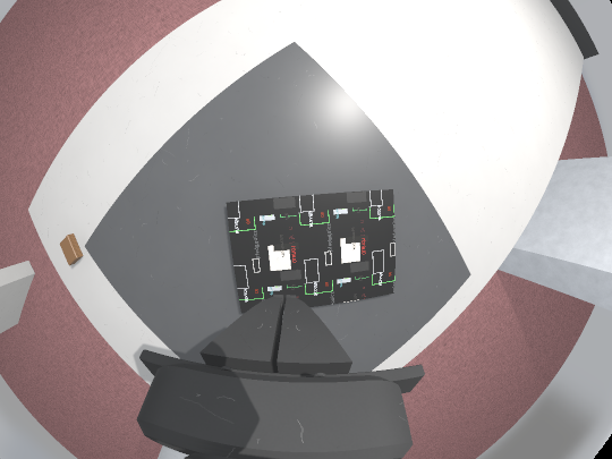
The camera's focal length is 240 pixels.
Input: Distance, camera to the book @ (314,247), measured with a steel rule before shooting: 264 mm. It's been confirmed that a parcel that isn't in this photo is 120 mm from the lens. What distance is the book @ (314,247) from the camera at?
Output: 264 mm
